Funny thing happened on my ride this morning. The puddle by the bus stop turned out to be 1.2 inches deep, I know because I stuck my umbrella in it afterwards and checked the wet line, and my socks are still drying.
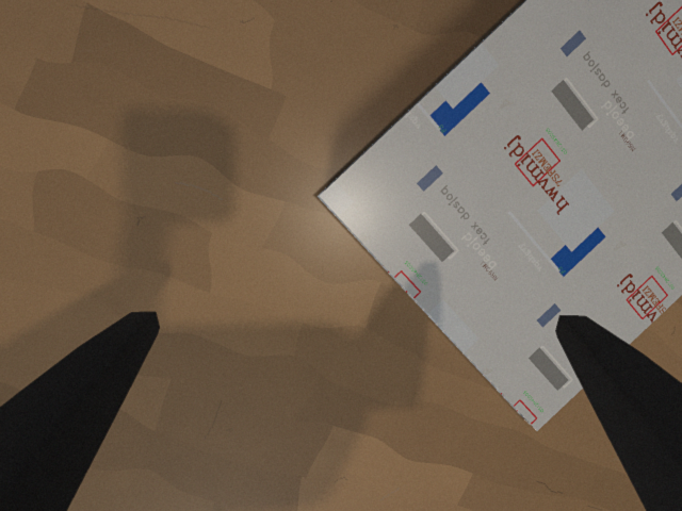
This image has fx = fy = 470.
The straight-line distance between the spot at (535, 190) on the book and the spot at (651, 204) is 2.4 inches.
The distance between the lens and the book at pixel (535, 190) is 8.6 inches.
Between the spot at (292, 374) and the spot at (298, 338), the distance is 0.7 inches.
